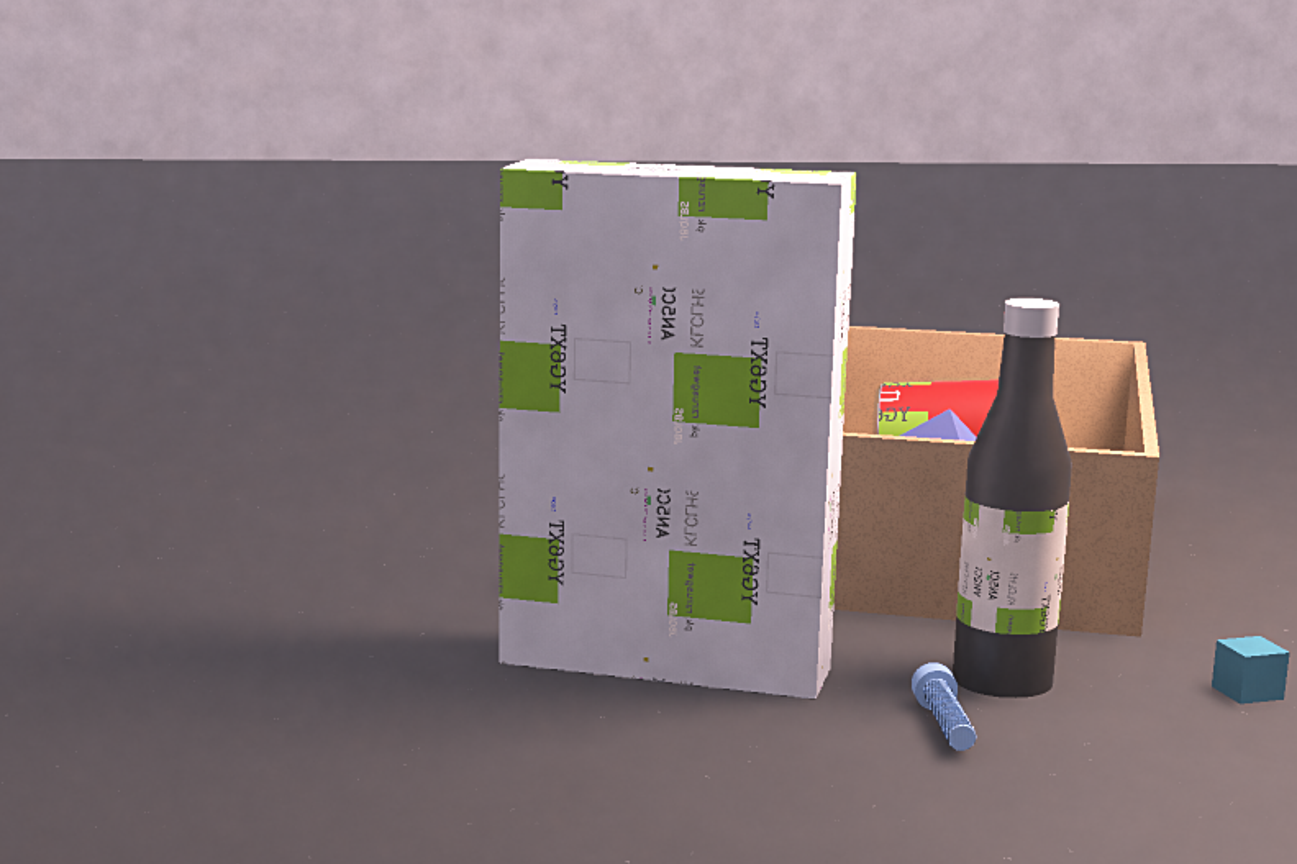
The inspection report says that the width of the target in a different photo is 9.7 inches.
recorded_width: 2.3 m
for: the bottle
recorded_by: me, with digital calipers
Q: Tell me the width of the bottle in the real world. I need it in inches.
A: Roughly 2.3 inches. The 2.3 m figure must have the wrong number or unit.
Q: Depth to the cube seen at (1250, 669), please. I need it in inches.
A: 46.5 inches
